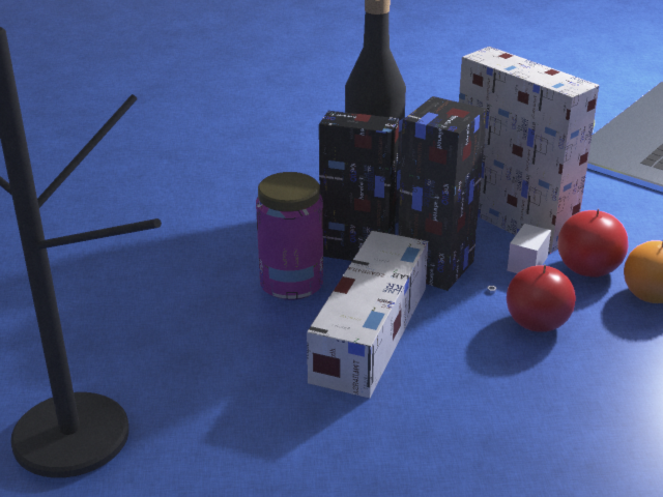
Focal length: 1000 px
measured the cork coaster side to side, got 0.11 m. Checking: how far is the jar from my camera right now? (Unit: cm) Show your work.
Actual span: about 7.4 cm
Edges: (258, 236), (322, 236)
Span in pixels = 322 - 258 = 64 px
Distance from the camera = focal length * actual span / span in pixels = 1000 * 7.4 / 64 = 115.6 cm
